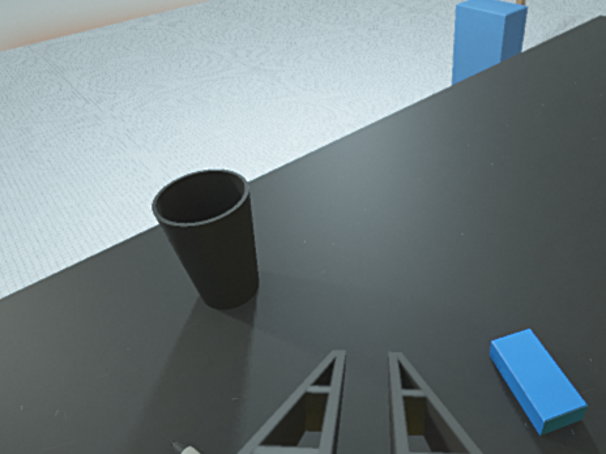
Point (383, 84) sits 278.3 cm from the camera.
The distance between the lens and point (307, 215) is 50.9 cm.
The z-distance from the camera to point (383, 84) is 278.3 cm.
